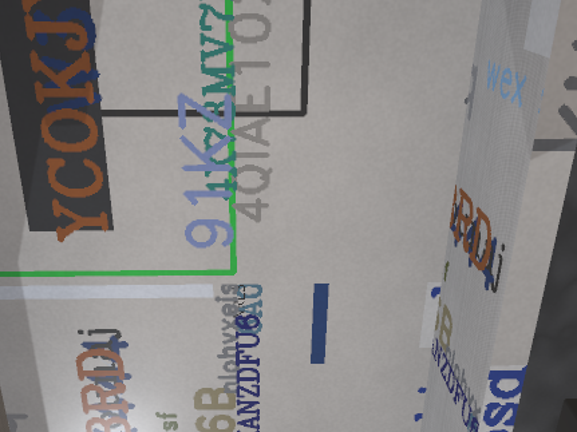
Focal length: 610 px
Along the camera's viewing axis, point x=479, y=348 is 11 centimeters out.
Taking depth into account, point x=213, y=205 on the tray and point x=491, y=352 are 6 centimeters apart.
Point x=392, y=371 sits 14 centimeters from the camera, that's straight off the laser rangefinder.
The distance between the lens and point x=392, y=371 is 14 centimeters.
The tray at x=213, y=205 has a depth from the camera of 12 centimeters.
